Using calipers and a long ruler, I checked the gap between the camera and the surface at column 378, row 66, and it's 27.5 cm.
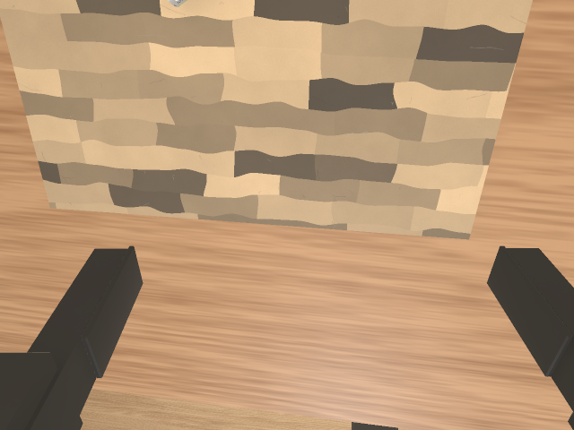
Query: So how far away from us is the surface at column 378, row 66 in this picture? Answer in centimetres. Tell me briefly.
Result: Based on your figure, 27.5 cm.
